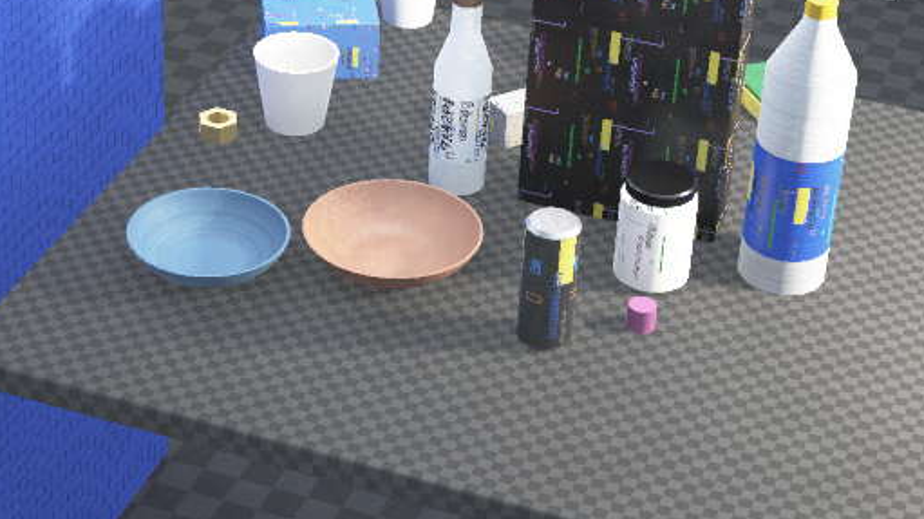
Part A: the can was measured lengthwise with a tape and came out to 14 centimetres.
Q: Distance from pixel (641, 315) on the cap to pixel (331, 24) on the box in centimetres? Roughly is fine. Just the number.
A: 58
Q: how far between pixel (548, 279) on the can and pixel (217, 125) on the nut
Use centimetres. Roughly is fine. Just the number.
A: 50
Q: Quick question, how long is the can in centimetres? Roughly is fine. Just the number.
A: 14
